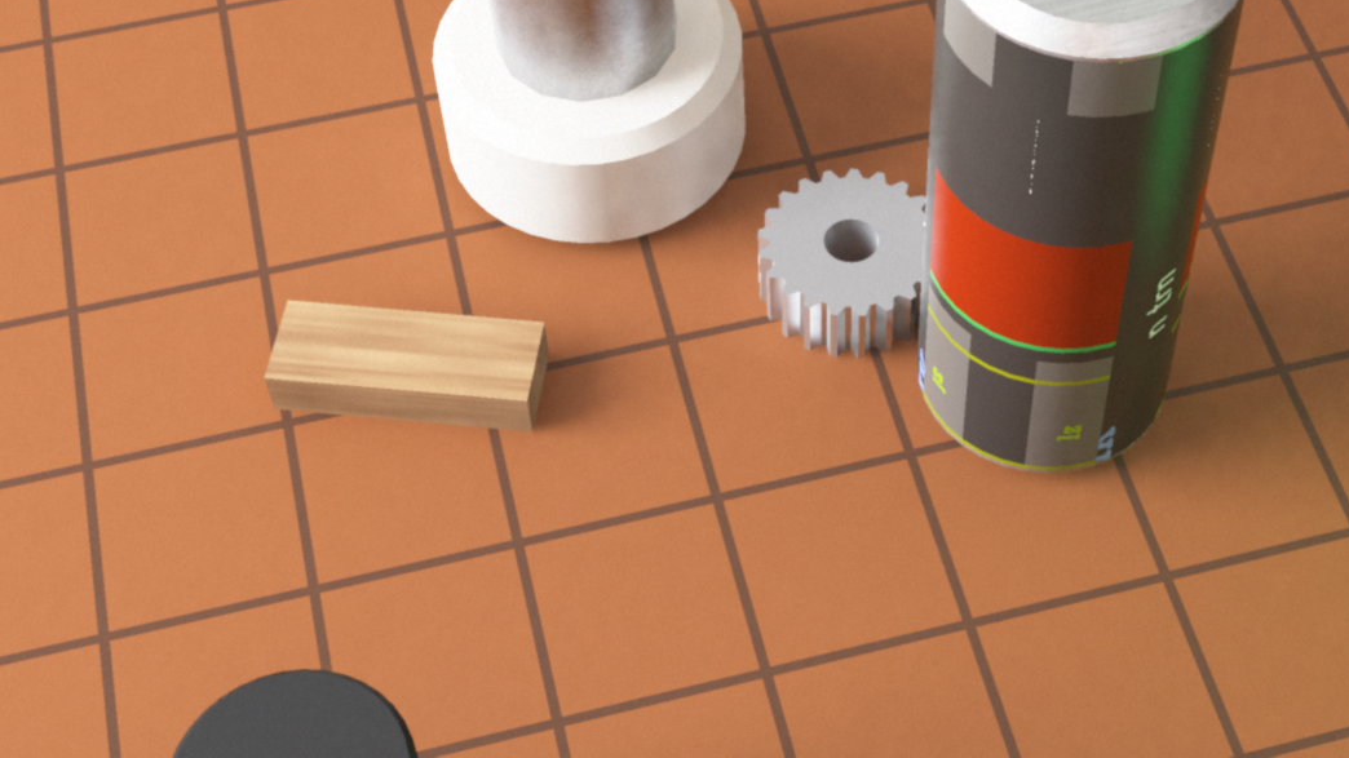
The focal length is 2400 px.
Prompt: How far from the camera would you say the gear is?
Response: Maybe 513 mm.

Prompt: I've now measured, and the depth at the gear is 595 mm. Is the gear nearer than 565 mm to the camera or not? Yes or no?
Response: No

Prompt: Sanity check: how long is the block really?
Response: 67 mm.

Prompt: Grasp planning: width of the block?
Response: 26 mm wide.

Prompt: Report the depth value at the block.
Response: Depth: 581 mm.

